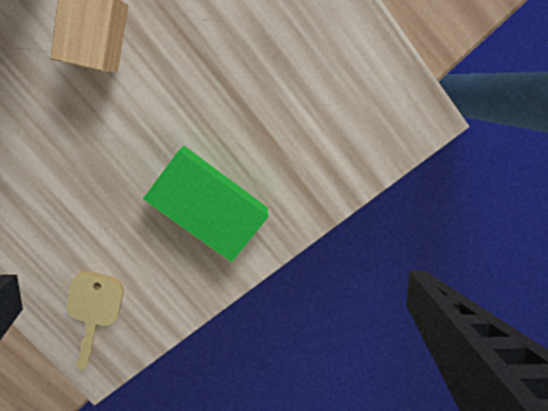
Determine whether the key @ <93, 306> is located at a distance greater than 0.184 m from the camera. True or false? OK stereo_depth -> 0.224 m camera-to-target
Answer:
true
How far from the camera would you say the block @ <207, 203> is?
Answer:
0.2 m
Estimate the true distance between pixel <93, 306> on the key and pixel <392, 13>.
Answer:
0.198 m
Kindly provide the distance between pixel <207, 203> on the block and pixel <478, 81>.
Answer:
0.786 m
